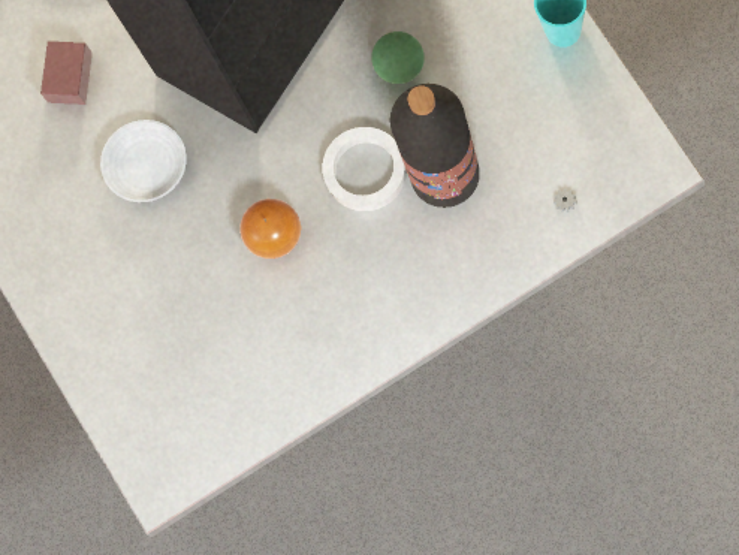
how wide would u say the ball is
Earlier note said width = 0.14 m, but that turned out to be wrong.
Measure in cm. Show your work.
Depth: about 291.7 cm
Edge pixels: (371, 57), (424, 57)
Span in pixels = 424 - 371 = 53 px
Focal length: about 2320 px
Physical span = depth * span in pixels / focal length = 291.7 * 53 / 2320 = 6.7 cm
